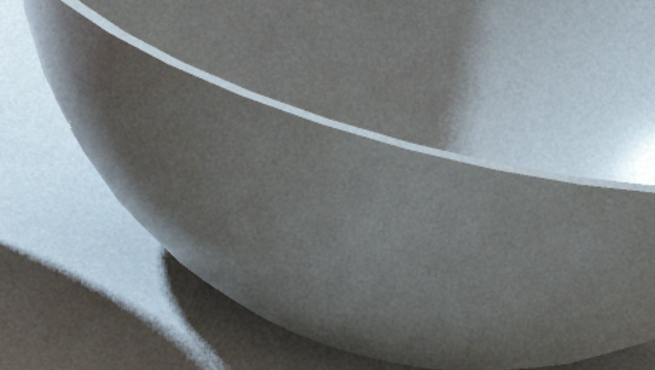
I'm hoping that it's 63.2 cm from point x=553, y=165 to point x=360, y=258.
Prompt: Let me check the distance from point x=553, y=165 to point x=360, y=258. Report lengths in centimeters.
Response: 10.9

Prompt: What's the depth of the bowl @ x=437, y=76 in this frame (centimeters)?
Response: 50.9

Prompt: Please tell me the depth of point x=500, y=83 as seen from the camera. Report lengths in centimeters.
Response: 50.8

